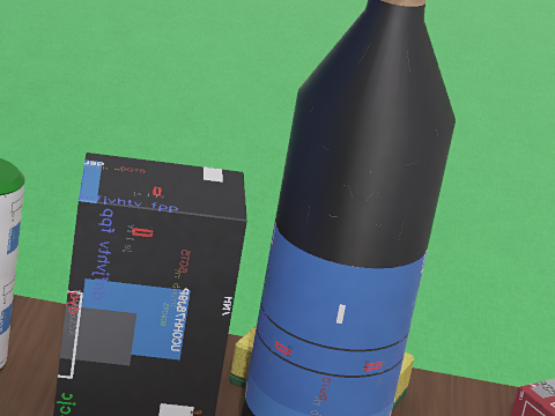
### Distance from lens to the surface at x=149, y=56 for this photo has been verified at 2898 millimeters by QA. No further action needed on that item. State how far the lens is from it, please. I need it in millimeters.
2898 millimeters

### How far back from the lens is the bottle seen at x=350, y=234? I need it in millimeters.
approximately 608 millimeters

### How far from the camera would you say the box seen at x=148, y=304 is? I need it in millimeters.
approximately 645 millimeters

